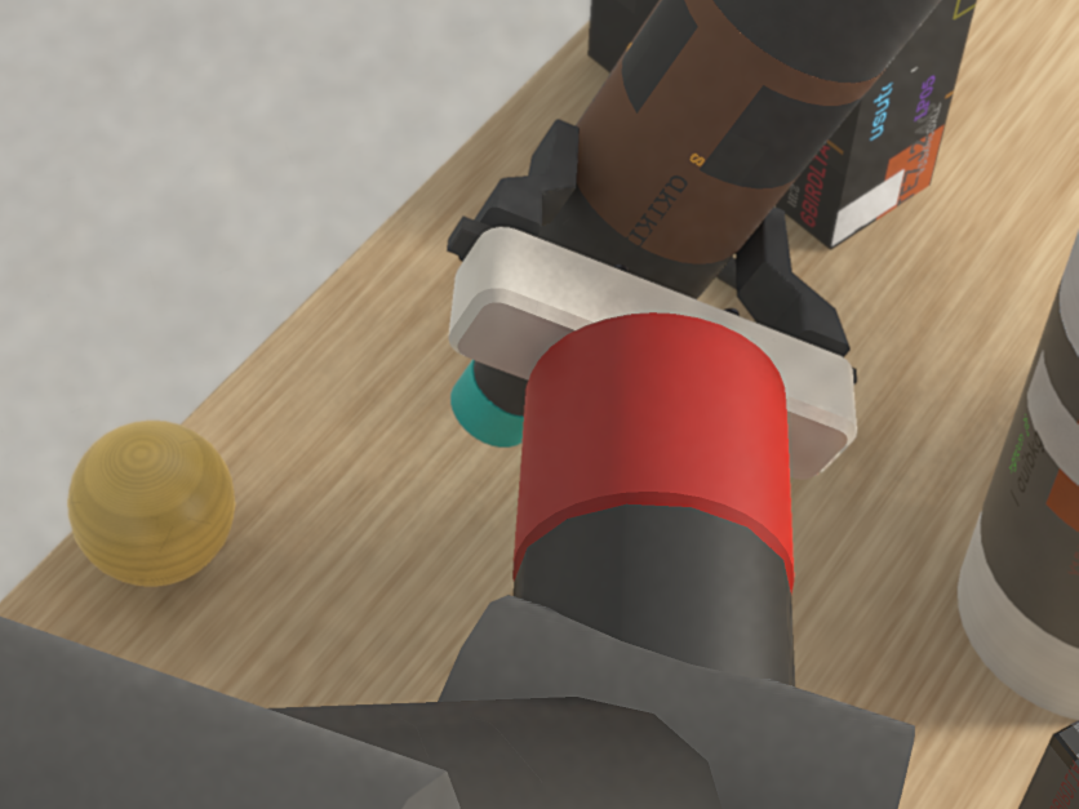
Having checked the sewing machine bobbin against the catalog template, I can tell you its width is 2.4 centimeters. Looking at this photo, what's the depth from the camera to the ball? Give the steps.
True size ≈ 5.5 cm
Opposite edges: (77, 465), (224, 539)
Size in pixels = √((224 − 77)² + (539 − 465)²) = 165 px
Focal length ≈ 1970 px
Distance = focal length × true size / size in pixels = 1970 × 5.5 / 165 = 65.7 cm
